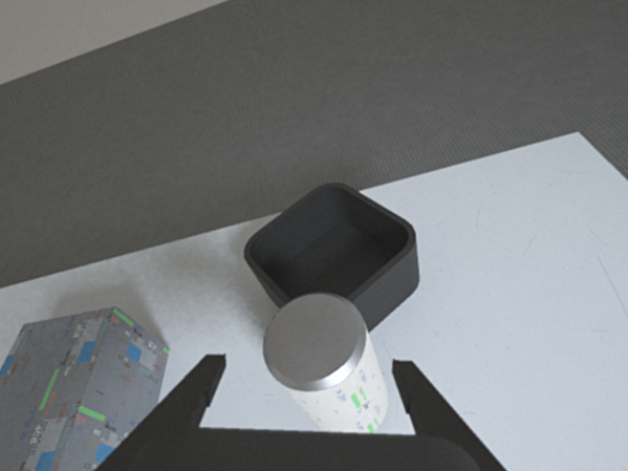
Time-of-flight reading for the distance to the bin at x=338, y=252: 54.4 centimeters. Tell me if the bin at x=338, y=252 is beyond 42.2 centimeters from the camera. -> Yep
